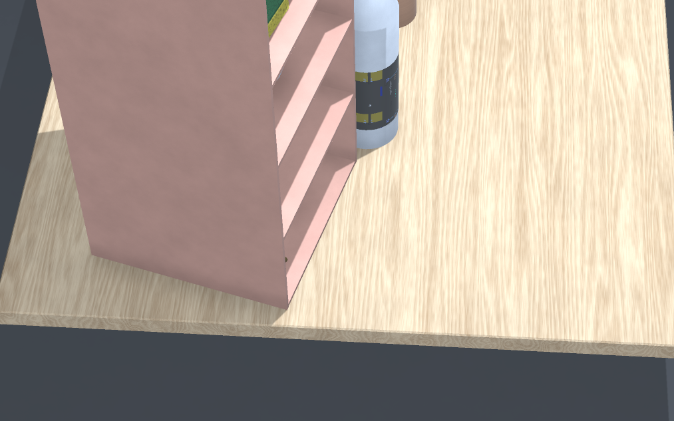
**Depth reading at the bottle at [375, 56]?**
2.25 meters.

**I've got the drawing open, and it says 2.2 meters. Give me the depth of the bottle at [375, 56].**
2.2 meters.

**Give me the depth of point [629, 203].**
2.27 meters.

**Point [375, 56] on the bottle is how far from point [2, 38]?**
1.42 meters.

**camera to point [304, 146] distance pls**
2.16 meters.

